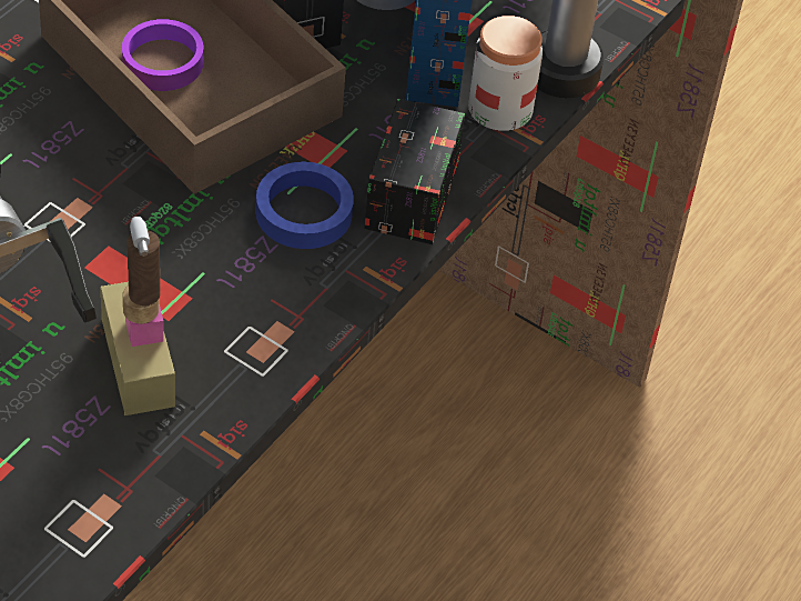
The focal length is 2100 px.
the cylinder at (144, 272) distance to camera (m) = 1.95
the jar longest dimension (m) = 0.13
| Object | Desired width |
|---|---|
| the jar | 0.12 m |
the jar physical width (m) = 0.07
